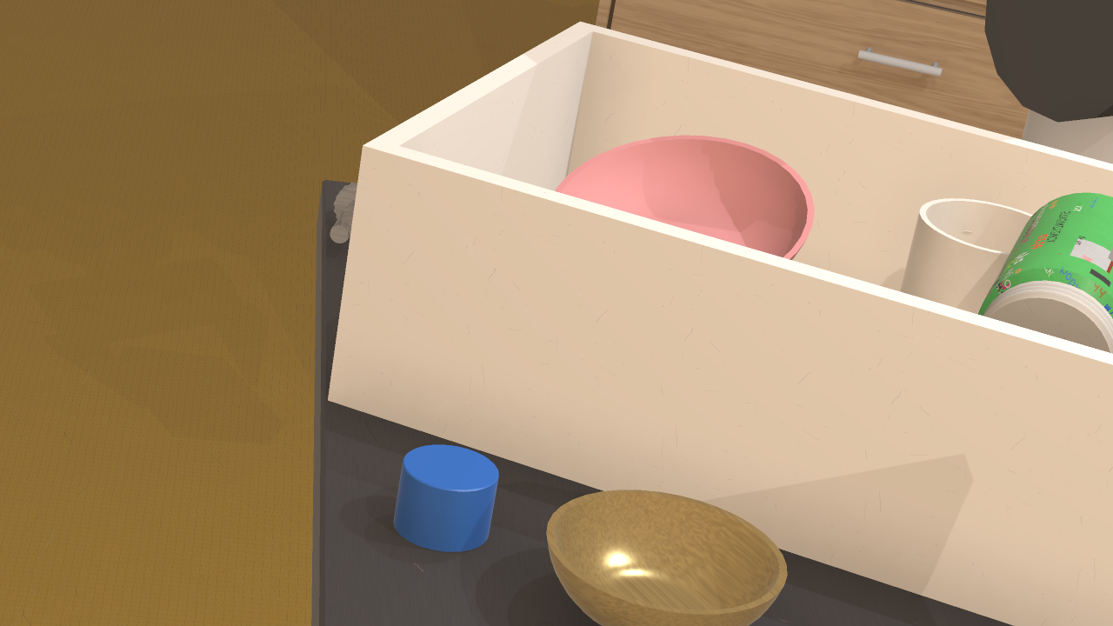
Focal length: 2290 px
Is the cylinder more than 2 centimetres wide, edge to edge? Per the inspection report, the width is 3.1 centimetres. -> Yep.
